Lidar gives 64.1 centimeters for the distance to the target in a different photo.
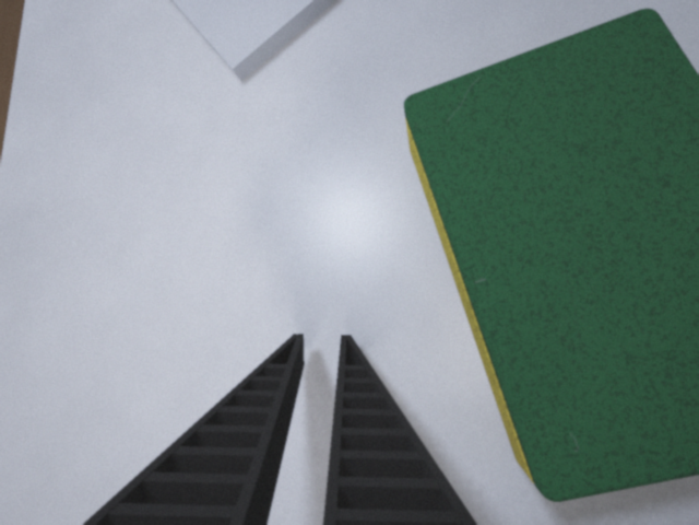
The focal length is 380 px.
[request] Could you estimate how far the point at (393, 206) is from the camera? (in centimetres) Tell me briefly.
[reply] I'd estimate 13.4 centimeters.
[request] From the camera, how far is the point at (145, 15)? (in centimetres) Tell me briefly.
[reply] Roughly 18.7 centimeters.
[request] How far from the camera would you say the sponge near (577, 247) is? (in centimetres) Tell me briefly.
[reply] I'd estimate 9.1 centimeters.
